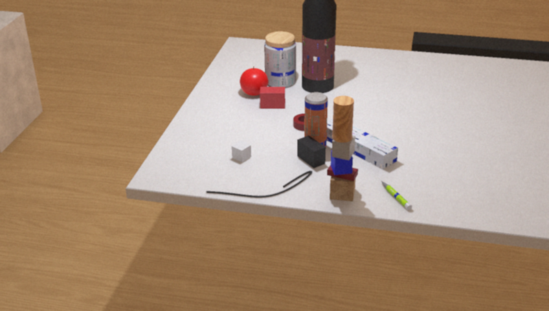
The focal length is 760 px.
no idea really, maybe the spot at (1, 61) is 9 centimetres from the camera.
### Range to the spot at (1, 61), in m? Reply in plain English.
I'd estimate 2.87 meters.

